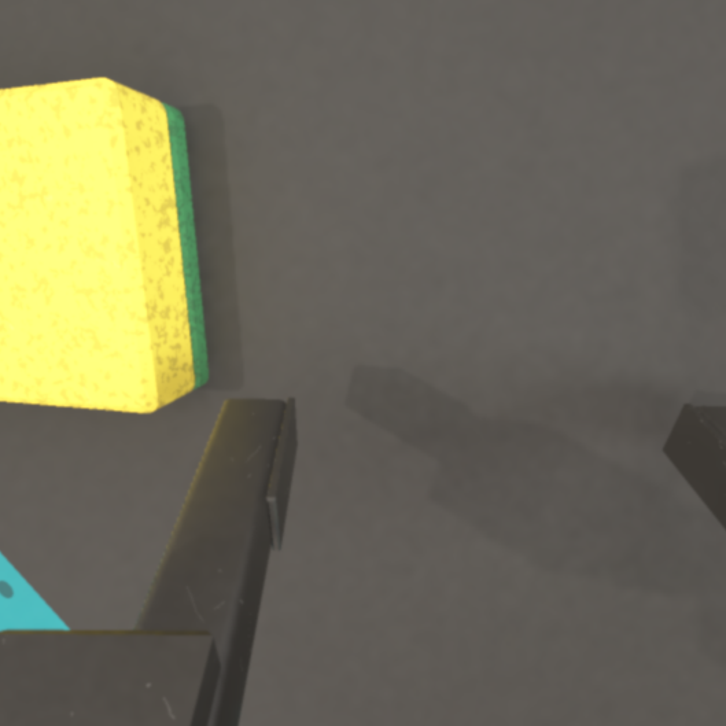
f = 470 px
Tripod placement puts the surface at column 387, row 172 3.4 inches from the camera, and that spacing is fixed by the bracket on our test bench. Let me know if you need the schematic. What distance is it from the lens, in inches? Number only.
3.4
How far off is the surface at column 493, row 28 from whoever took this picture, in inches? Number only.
3
